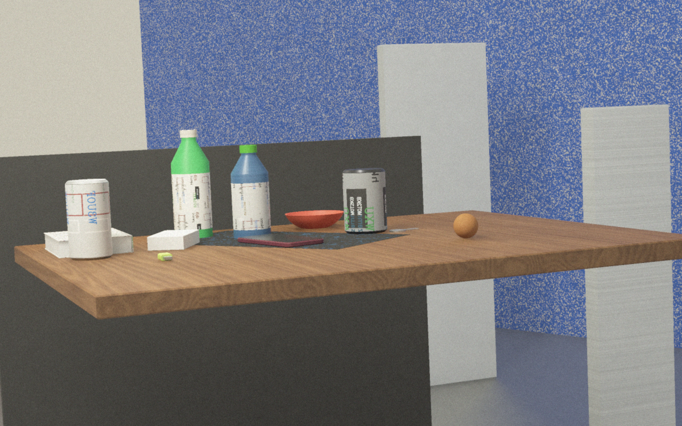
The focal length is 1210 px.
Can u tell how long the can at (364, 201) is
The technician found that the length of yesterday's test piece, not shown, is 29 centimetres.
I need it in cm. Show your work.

Depth: about 207.1 cm
Opposite edges: (363, 168), (366, 233)
Size in the image = sqrt((366 - 363)^2 + (233 - 168)^2) = 65 px
Real size = depth * size in the image / focal length = 207.1 * 65 / 1210 = 11.1 cm
